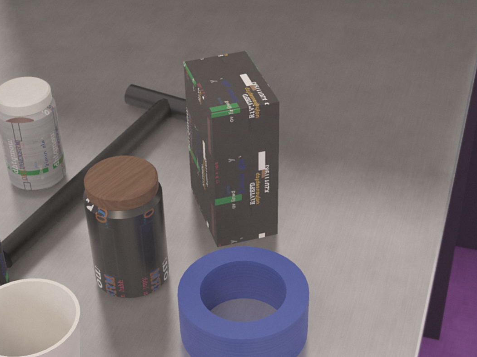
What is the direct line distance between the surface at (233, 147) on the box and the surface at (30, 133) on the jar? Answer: 232mm
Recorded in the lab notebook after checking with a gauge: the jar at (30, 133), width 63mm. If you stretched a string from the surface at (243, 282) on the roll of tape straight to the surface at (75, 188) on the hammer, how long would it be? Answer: 232mm
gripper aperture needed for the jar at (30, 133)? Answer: 63mm
